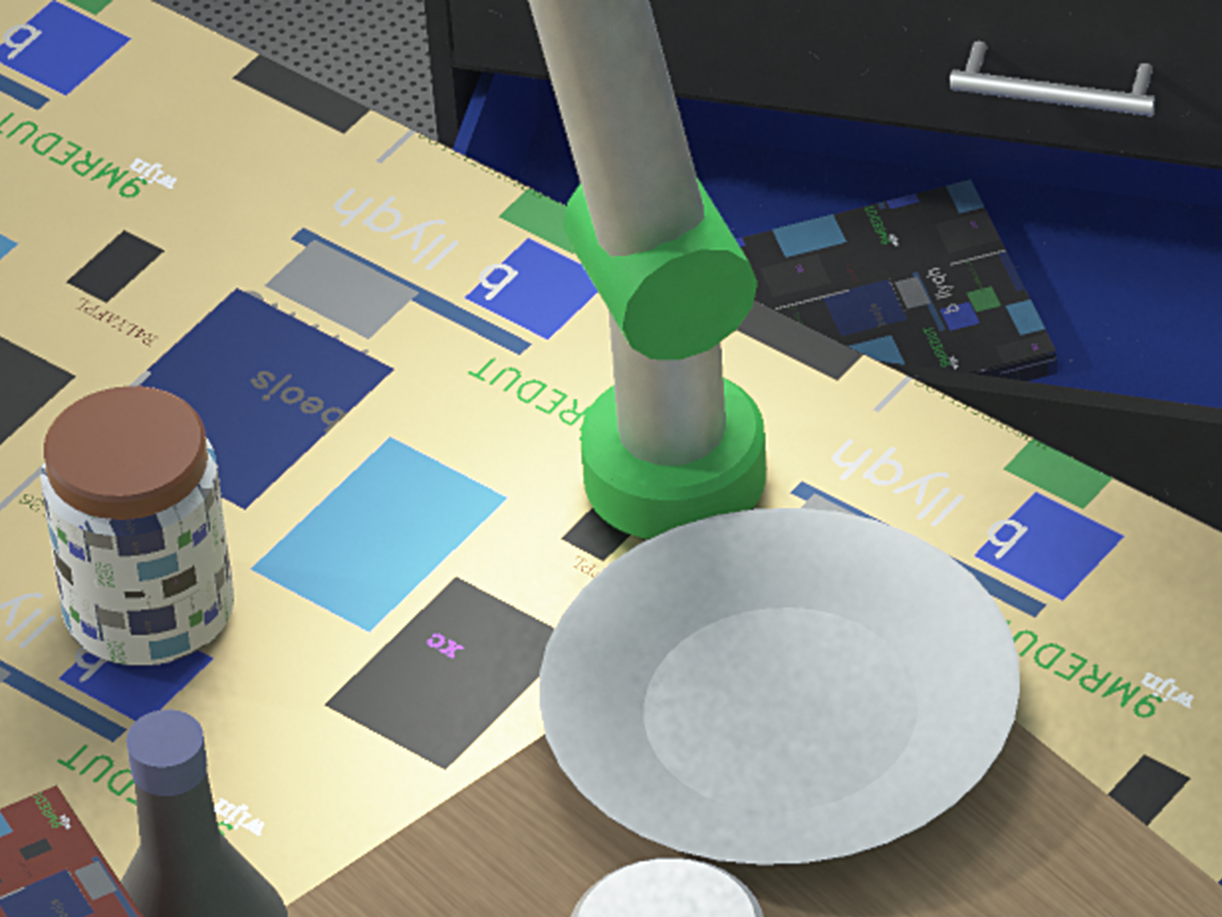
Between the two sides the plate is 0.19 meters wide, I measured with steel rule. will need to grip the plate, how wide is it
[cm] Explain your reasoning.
Real span ~ 19.0 cm (your figure)
There's nothing to calculate: the width is 19.0 cm.
